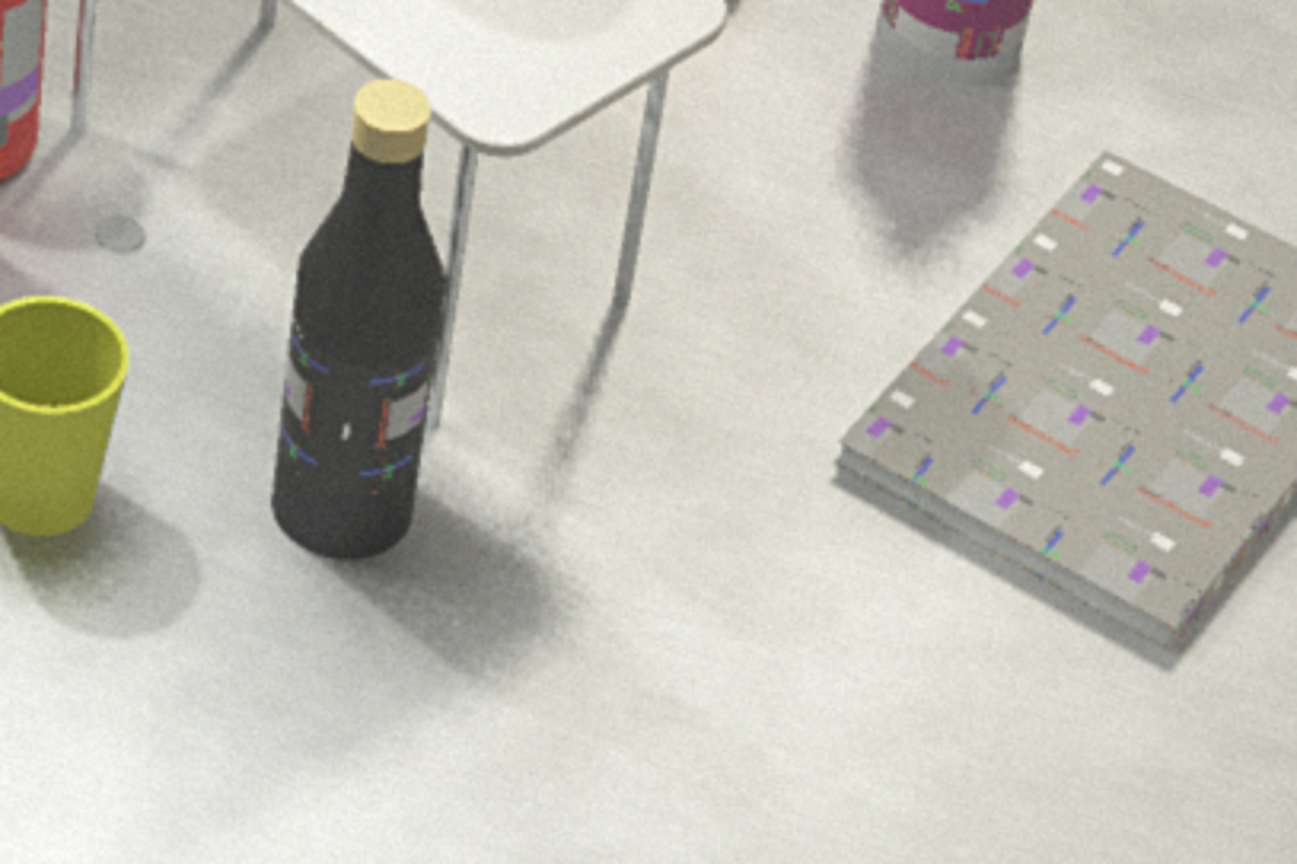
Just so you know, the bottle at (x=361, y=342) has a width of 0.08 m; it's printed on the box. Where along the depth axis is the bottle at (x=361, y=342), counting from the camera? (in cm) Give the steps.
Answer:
Actual size = 8.0 cm (from the question)
Edge pixels: (295, 311), (437, 328)
Size in the image = √((437 - 295)² + (328 - 311)²) = 143 px
Focal length ≈ 4940 px
Distance from the camera = focal length × actual size / size in the image = 4940 × 8.0 / 143 = 276.4 cm
